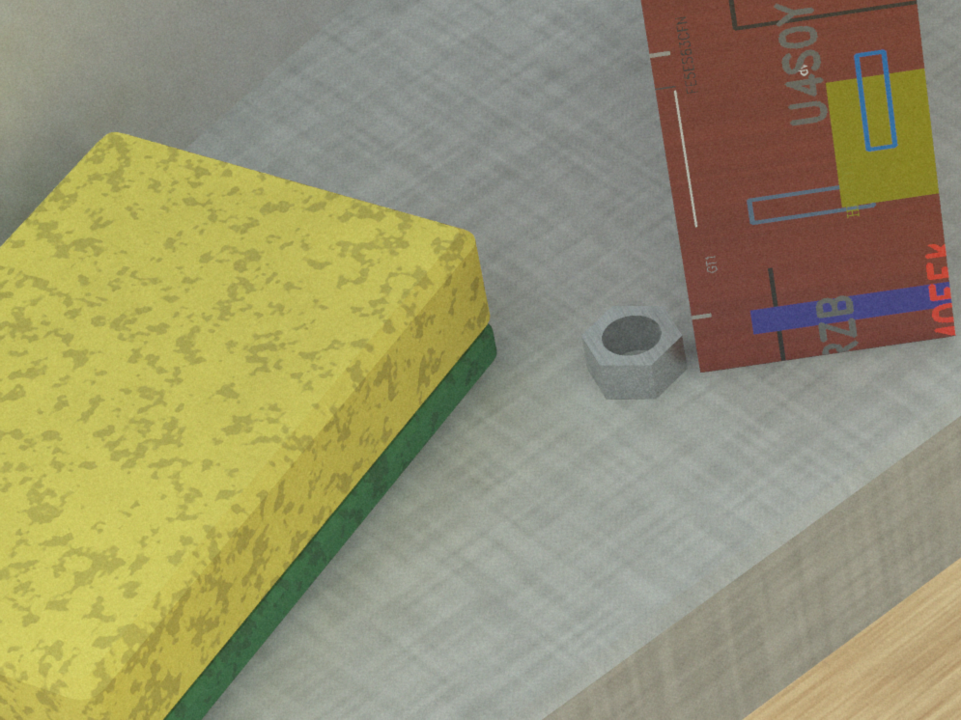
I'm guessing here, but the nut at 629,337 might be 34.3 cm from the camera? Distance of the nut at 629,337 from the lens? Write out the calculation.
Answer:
Actual span ≈ 1.4 cm
Opposite edges: (584, 352), (684, 352)
Span in pixels = 684 - 584 = 100 px
Focal length ≈ 5200 px
Distance = focal length × actual span / span in pixels = 5200 × 1.4 / 100 = 72.8 cm
